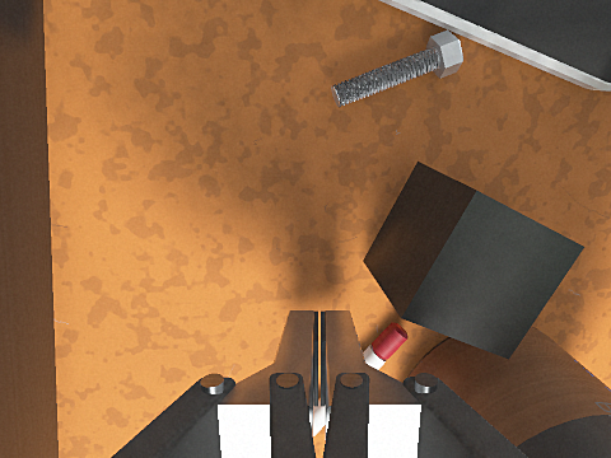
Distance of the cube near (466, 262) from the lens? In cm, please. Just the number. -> 10.1
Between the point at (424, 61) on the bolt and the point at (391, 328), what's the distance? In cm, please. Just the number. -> 8
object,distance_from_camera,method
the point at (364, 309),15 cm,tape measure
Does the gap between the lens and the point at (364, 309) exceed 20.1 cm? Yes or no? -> No.
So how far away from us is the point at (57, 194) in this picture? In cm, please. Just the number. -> 12.3
